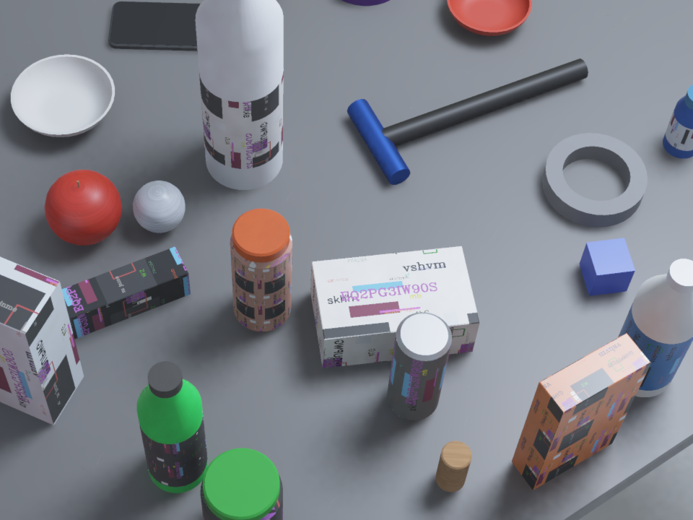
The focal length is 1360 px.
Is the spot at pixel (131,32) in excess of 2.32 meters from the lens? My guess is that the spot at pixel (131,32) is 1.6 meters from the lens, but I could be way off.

No

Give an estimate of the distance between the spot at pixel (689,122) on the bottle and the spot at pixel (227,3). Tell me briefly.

Just about 0.55 meters.

